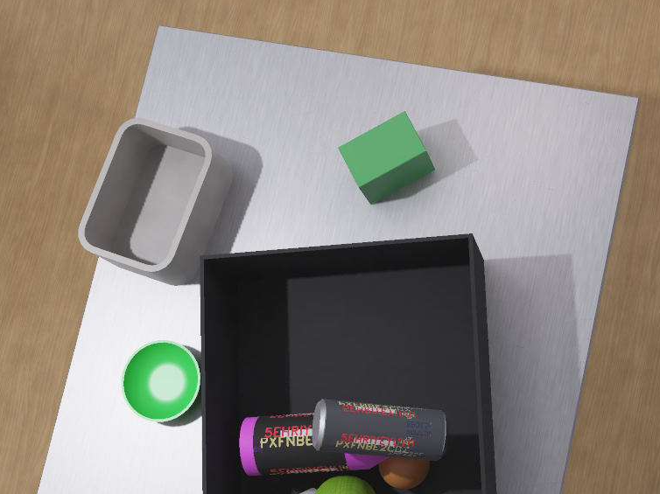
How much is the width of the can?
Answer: Approximately 51mm
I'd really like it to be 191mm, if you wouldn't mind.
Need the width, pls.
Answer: Approximately 51mm
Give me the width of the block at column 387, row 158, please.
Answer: Approximately 87mm
